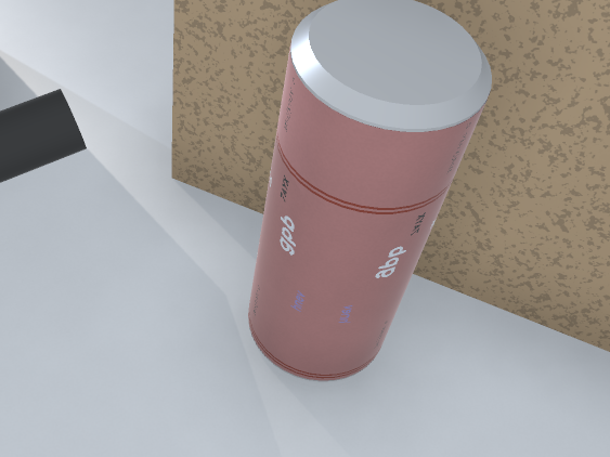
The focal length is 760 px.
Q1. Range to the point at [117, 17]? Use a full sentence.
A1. The depth of the point at [117, 17] is 15.8 inches.

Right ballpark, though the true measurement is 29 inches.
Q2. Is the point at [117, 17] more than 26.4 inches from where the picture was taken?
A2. yes

